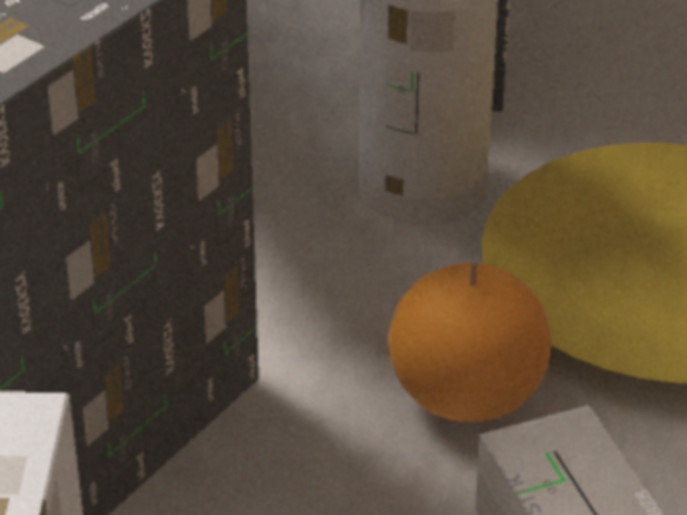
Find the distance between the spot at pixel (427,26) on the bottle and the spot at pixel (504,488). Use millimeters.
209

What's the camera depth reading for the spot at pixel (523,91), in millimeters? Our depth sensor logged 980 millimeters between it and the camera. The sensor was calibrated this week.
980

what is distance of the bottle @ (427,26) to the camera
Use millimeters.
828

